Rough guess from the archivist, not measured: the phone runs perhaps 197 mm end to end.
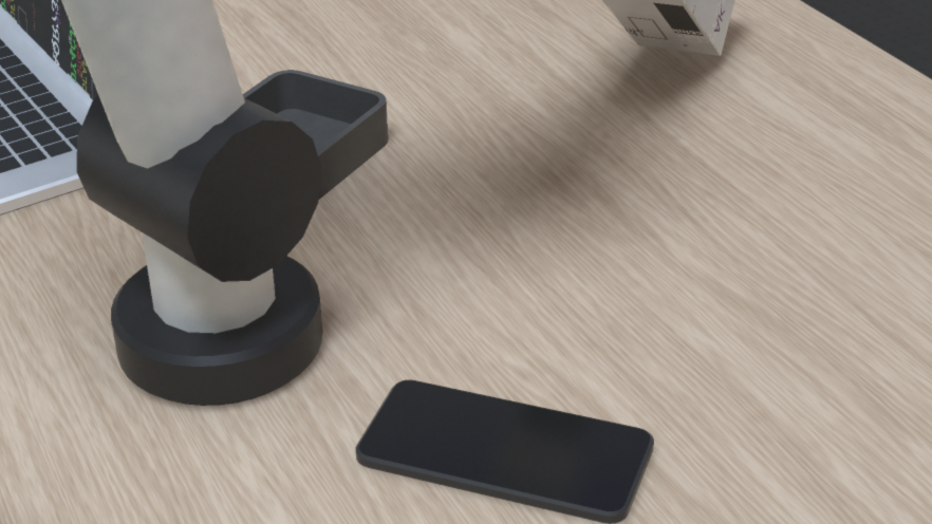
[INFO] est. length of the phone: 149 mm
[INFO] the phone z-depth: 842 mm
